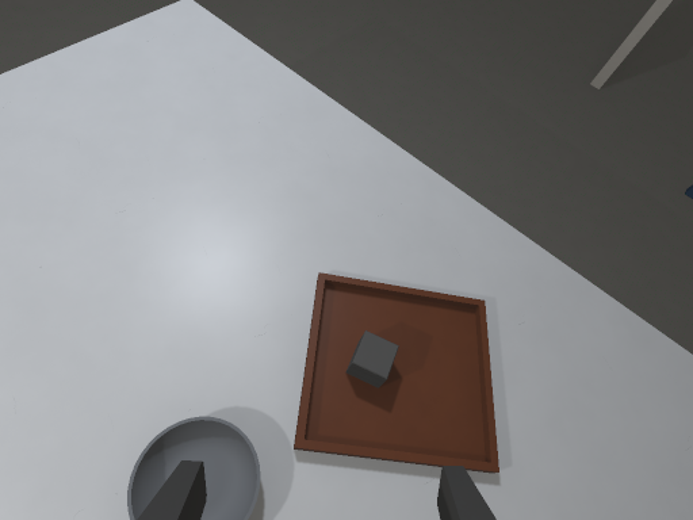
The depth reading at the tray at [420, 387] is 0.46 metres.
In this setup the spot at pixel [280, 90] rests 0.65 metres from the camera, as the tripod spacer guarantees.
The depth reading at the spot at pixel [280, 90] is 0.65 metres.
